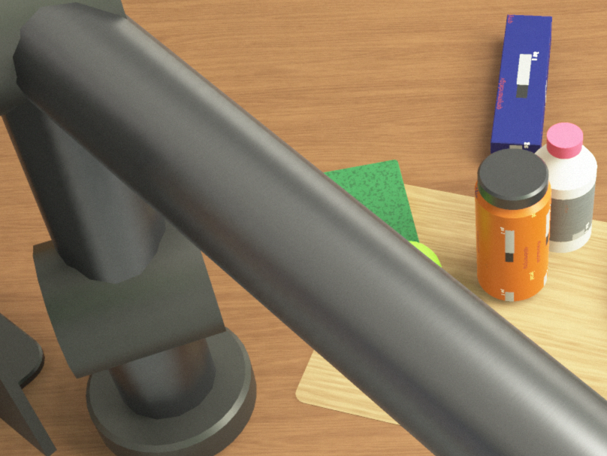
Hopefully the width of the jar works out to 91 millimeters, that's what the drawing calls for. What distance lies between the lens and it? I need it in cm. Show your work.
Real span ≈ 6.0 cm
Edges: (475, 224), (549, 224)
Span in pixels = 549 - 475 = 74 px
Focal length ≈ 1180 px
Depth = focal length × real span / span in pixels = 1180 × 6.0 / 74 = 95.7 cm
